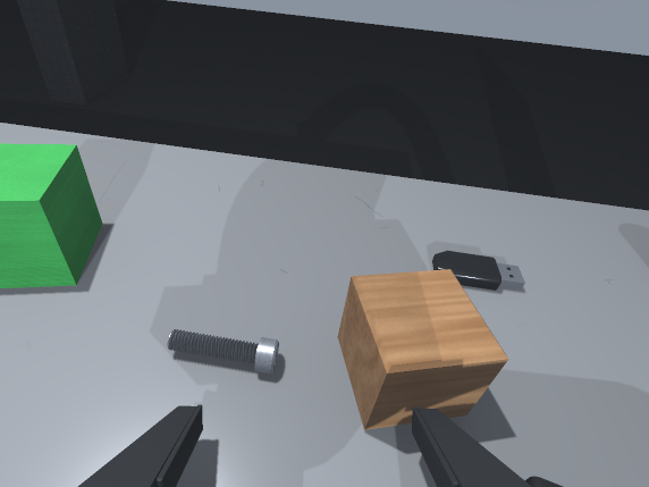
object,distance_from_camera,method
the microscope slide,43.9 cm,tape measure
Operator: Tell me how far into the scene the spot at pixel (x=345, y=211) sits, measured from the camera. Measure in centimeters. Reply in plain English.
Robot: About 22.9 cm.
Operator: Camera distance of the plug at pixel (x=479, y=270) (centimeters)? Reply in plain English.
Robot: About 18.8 cm.
